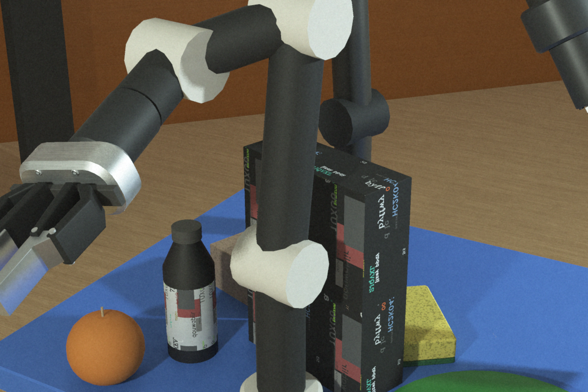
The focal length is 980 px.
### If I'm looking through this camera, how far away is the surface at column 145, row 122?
About 72.3 centimeters.

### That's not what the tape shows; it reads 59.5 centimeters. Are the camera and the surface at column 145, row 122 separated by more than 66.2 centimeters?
no

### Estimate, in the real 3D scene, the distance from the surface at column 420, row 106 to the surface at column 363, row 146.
Straight line: 251.6 centimeters.

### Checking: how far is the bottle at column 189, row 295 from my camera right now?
80 centimeters.

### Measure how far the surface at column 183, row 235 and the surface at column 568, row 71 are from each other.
Straight line: 32.9 centimeters.

